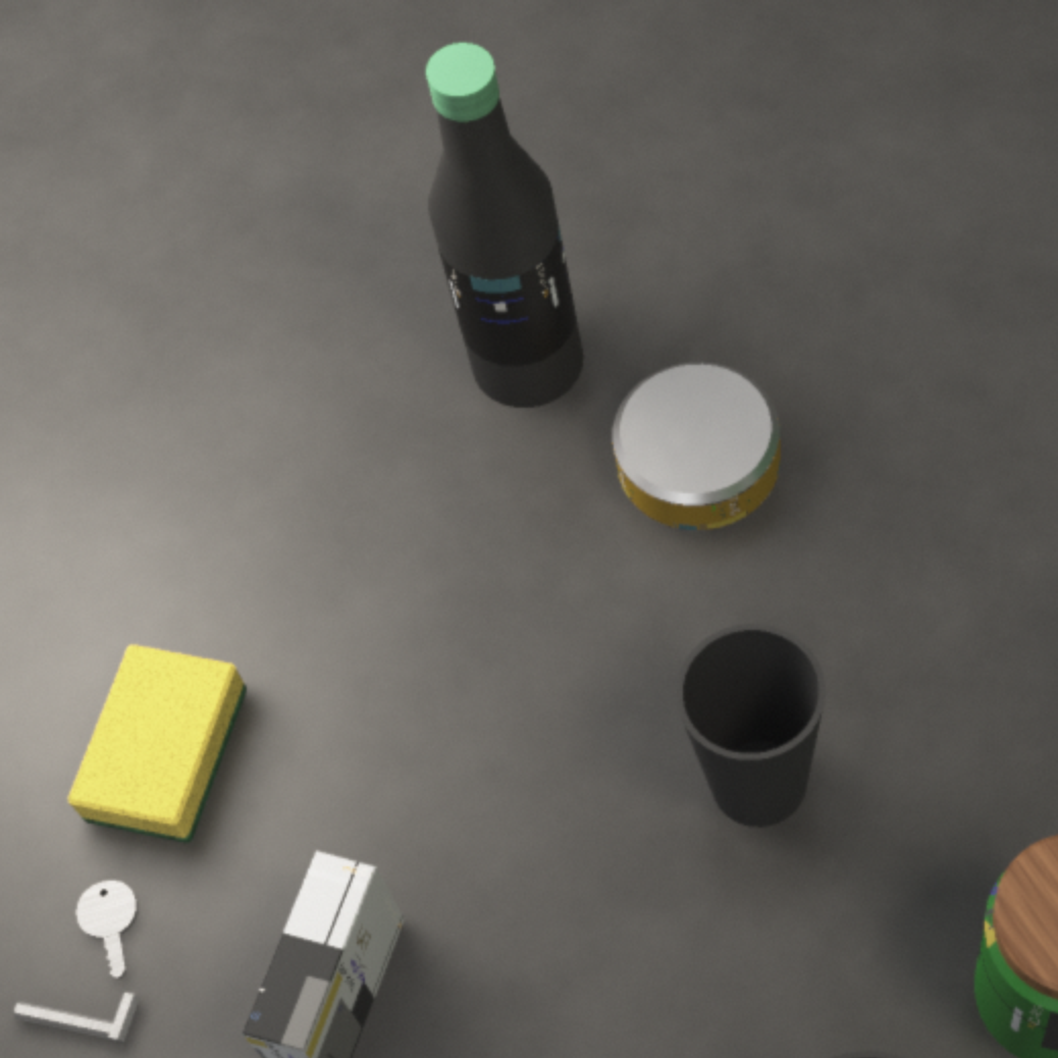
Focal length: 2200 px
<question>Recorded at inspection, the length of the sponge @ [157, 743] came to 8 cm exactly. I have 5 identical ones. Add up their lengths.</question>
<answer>40 cm</answer>
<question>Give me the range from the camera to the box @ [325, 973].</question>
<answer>87 cm</answer>
